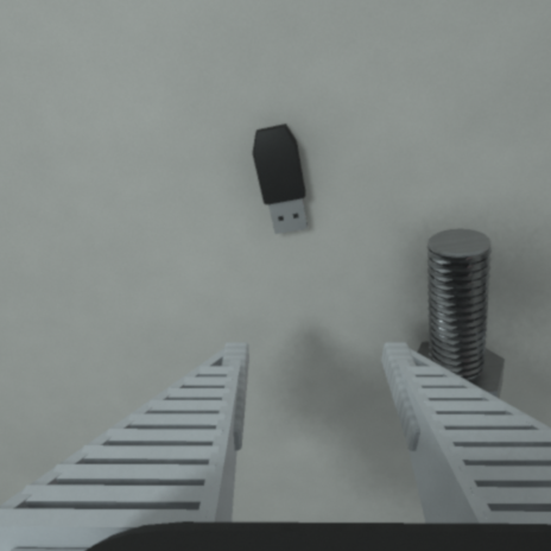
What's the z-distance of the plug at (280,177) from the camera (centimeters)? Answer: 13.9 cm.
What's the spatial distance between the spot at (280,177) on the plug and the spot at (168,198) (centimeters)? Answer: 4.3 cm.
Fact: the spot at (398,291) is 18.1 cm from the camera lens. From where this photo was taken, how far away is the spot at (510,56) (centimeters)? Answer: 13.6 cm.
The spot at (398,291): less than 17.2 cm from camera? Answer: No.
